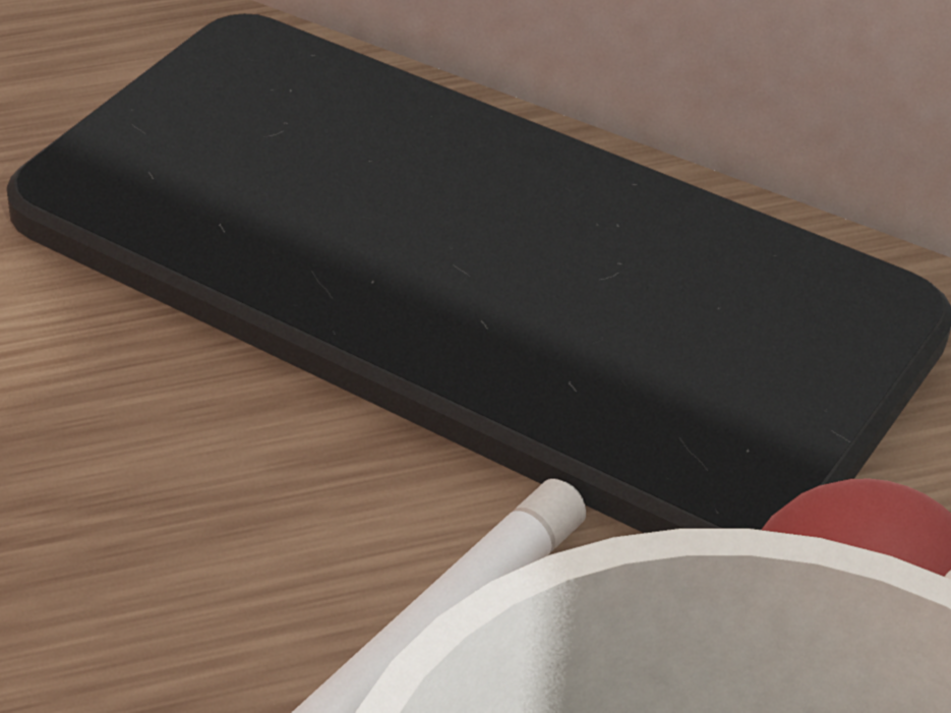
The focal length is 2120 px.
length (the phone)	0.16 metres
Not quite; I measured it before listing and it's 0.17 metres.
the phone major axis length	0.17 metres
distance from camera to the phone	0.39 metres
